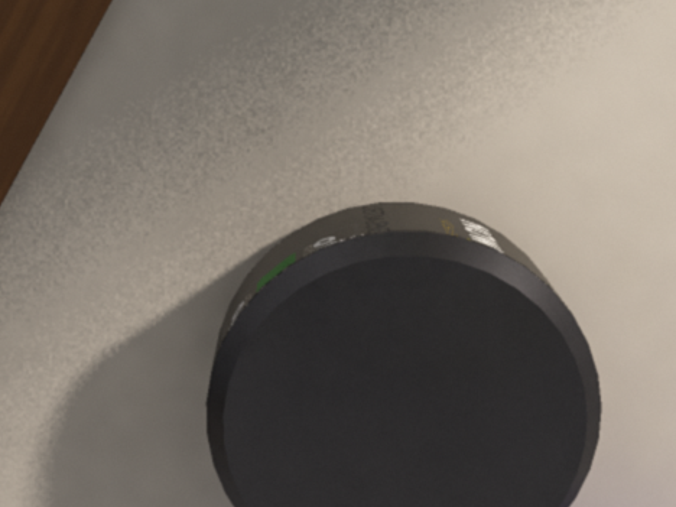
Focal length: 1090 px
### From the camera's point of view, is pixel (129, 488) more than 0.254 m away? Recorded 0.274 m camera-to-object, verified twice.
yes

